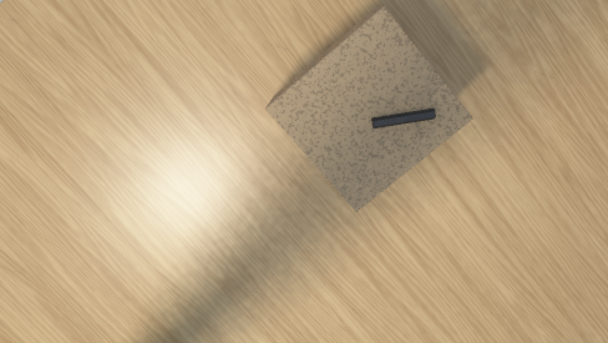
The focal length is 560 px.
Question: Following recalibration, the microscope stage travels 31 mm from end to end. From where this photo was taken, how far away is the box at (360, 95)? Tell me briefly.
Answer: 420 mm or so.

